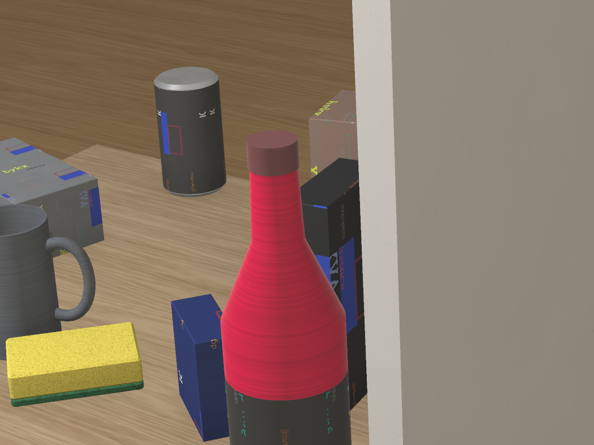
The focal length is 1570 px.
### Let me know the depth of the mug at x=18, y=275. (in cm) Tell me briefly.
It's 128.4 centimeters away.

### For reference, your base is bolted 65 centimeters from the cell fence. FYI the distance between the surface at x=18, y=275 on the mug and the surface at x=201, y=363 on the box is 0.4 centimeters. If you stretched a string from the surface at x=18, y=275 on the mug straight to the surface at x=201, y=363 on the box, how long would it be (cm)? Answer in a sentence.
About 21.4 centimeters, going by the photo. Is 0.4 centimeters a typo?

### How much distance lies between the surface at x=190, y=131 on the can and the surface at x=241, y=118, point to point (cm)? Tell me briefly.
Straight line: 220.1 centimeters.

